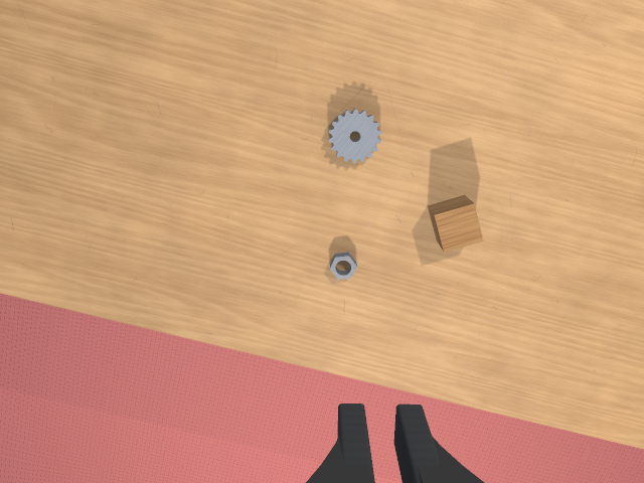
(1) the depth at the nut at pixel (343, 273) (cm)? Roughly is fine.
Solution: 42
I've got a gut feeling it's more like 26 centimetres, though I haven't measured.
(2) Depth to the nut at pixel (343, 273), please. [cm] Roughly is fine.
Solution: 42
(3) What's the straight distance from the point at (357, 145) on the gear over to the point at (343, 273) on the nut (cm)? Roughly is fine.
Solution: 11
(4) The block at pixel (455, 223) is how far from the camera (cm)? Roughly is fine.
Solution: 38
